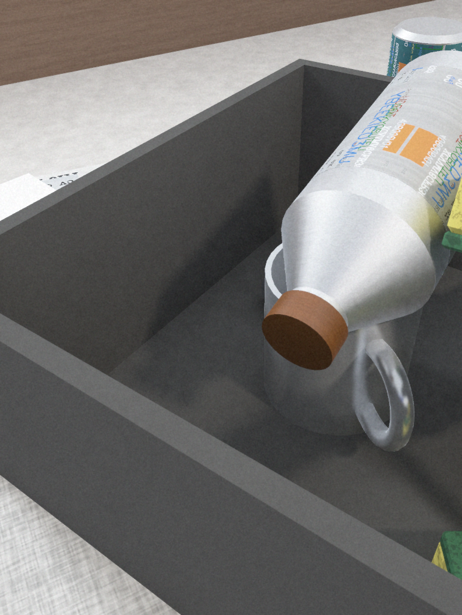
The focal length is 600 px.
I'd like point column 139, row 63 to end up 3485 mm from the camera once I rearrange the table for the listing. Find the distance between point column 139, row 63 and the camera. 3124 mm
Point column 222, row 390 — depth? 339 mm
